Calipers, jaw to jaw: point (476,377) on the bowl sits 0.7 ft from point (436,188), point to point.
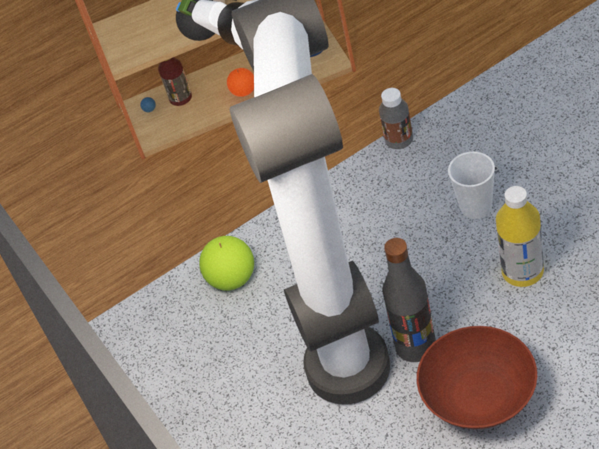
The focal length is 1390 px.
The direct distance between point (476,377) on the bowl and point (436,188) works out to 0.7 ft.
